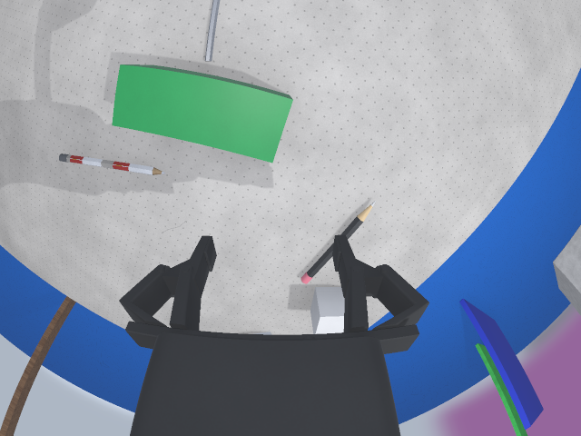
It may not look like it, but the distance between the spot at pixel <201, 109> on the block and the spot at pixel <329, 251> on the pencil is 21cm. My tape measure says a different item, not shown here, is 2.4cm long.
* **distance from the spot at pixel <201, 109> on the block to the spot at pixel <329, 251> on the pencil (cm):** 21
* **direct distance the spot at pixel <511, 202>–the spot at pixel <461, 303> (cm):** 91.2
